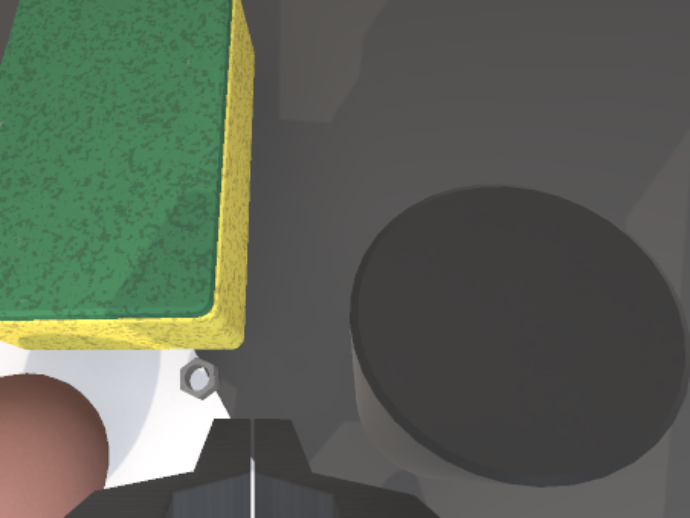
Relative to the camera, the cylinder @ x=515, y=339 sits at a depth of 6.5 centimetres.
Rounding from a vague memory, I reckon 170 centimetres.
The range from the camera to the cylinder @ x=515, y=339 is 6.5 centimetres.
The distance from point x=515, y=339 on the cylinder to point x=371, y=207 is 9.9 centimetres.
